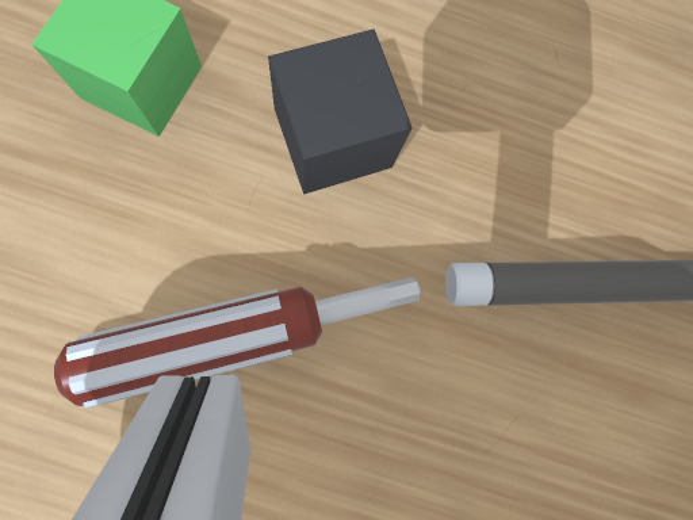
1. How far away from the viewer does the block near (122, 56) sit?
133 mm
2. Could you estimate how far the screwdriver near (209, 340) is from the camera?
132 mm
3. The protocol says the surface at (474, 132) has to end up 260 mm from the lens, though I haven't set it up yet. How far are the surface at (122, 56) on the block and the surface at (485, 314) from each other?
135 mm
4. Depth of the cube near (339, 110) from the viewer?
133 mm
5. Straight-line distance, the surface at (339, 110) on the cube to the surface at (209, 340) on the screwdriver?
73 mm
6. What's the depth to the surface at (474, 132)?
171 mm
